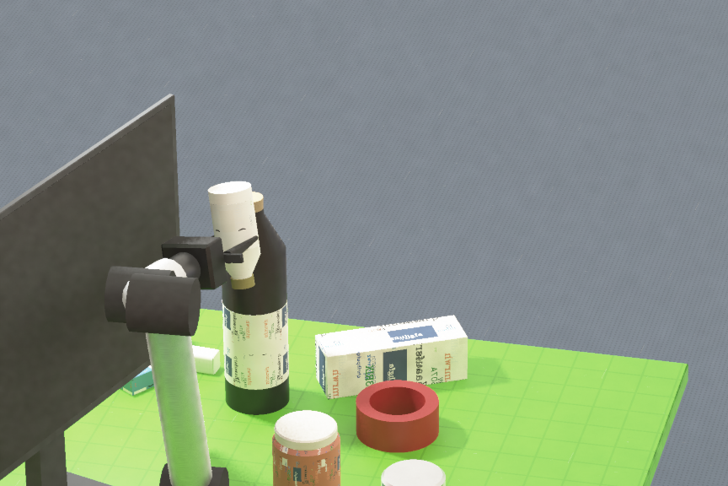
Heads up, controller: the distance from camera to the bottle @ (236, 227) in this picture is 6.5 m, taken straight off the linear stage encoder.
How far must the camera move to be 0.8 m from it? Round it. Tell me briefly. It works out to 5.7 m.
